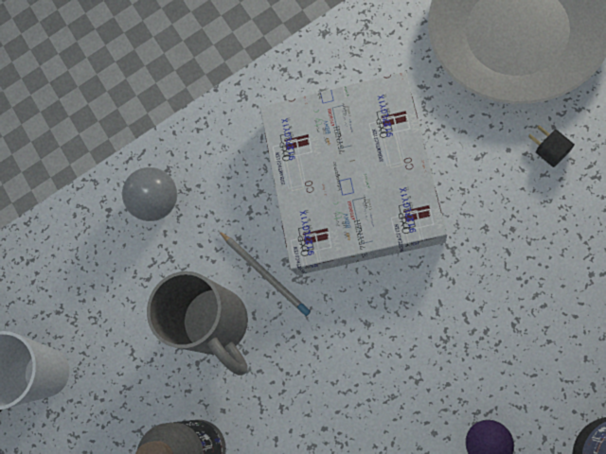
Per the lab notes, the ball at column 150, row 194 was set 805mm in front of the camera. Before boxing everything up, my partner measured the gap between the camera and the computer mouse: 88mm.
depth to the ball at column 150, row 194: 805mm.
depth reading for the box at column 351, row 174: 791mm.
